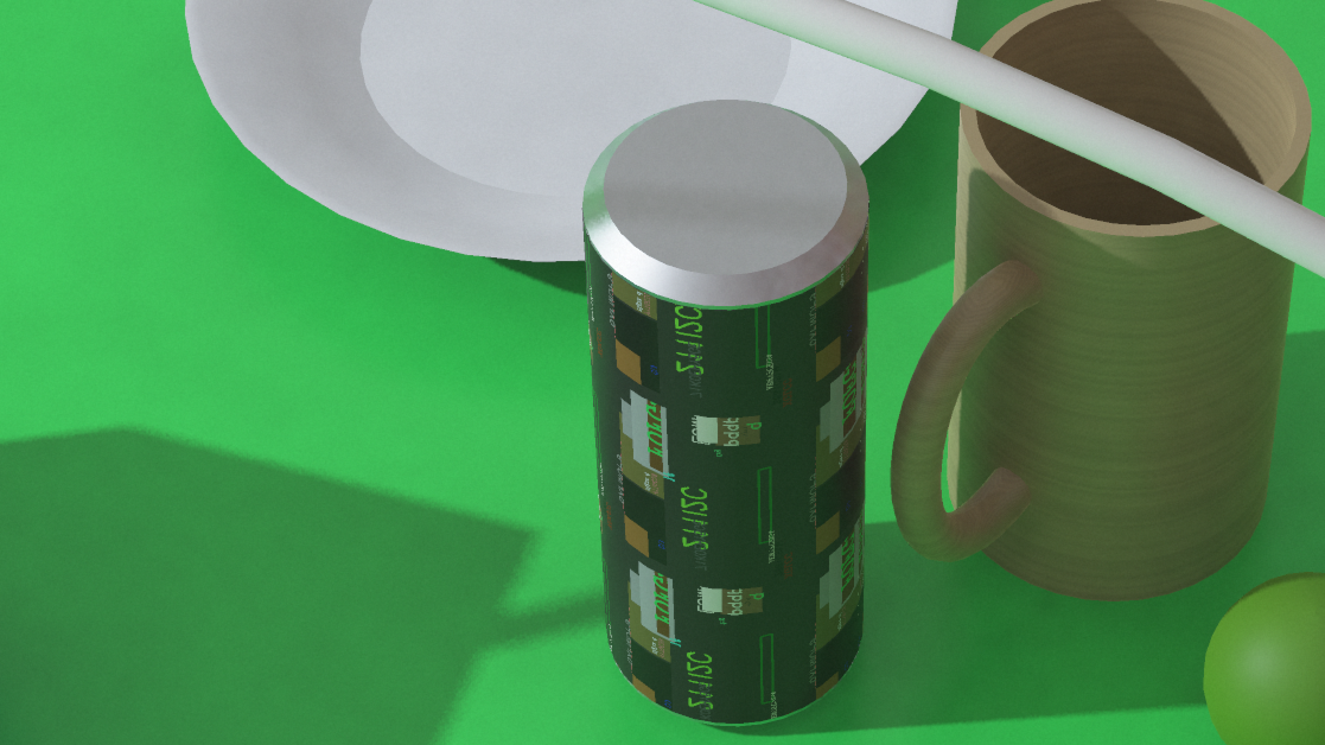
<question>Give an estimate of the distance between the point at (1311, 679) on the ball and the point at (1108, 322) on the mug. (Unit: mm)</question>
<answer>My estimate is 80 millimetres.</answer>
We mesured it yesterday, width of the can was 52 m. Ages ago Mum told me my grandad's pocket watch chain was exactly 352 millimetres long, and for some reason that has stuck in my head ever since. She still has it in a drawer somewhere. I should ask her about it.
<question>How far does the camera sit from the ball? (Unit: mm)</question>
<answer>Estimated at 852 millimetres.</answer>
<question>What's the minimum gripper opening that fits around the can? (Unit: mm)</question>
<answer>It looks closer to 52 millimetres, so I'd double-check that 52 m.</answer>
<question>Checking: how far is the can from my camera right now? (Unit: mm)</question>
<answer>Roughly 814 millimetres from the viewpoint.</answer>
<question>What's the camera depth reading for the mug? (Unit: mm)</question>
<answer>The mug sits about 849 millimetres away.</answer>
